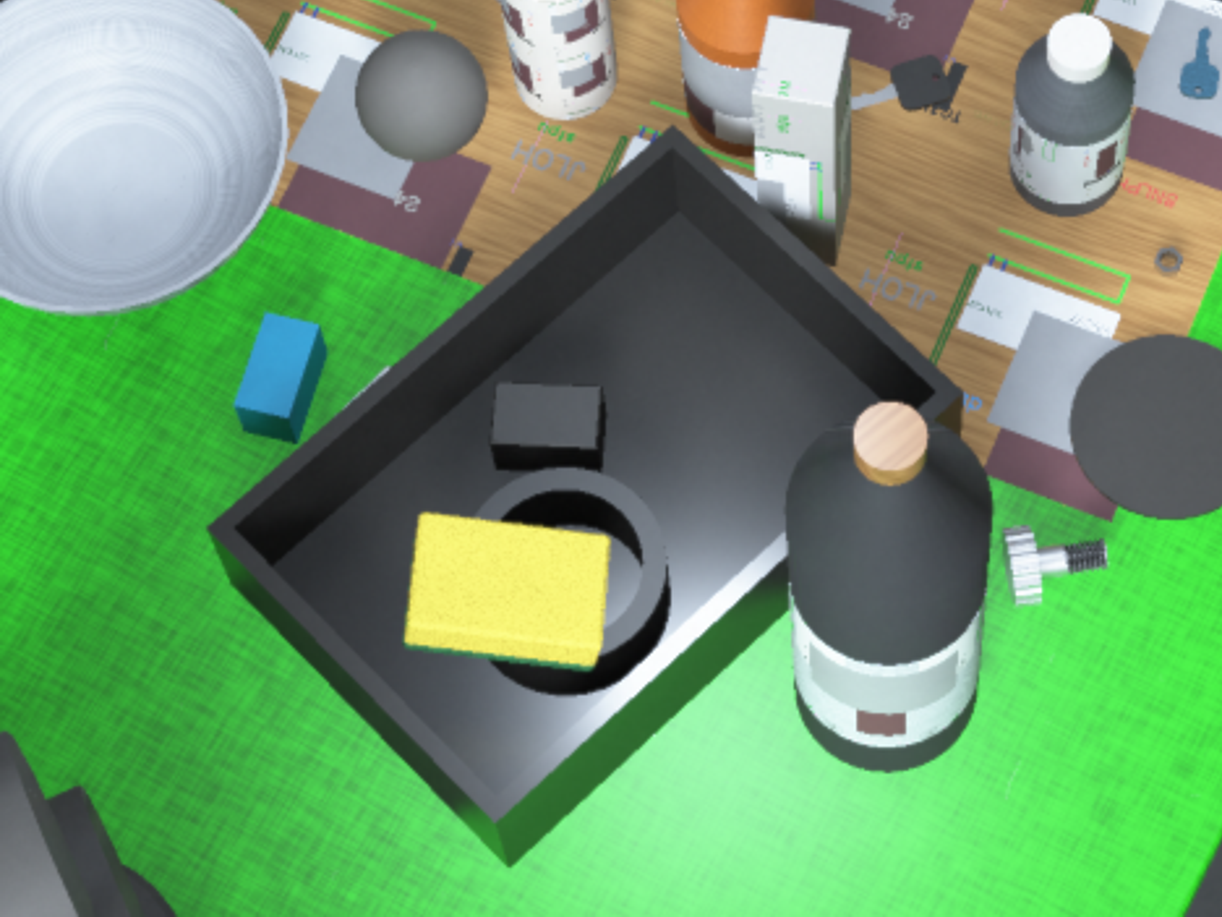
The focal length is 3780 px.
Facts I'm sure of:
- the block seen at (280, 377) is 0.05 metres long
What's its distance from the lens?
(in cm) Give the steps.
Real size: about 5.0 cm (from the question)
Endpoints: (262, 434), (299, 323)
Size in the image = sqrt((299 - 262)^2 + (434 - 323)^2) = 117 px
Distance = focal length * real size / size in the image = 3780 * 5.0 / 117 = 161.5 cm
